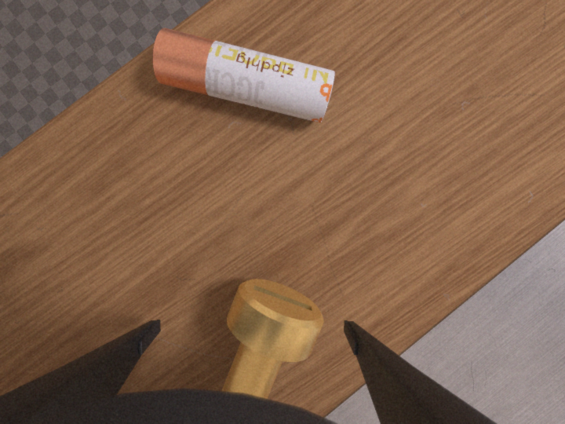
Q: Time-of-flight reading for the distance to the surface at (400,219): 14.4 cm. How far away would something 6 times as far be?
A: 86.4 cm
